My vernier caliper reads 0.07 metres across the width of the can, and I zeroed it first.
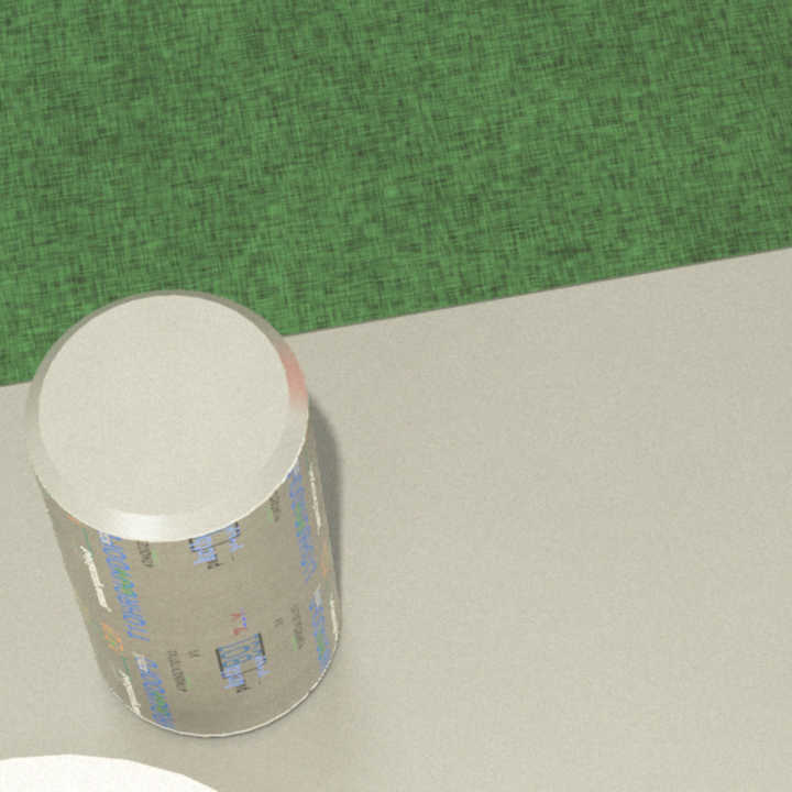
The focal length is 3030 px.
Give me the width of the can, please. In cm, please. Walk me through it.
Physical size = 7.0 cm (as stated)
No estimate is needed, so the answer is 7.0 cm.
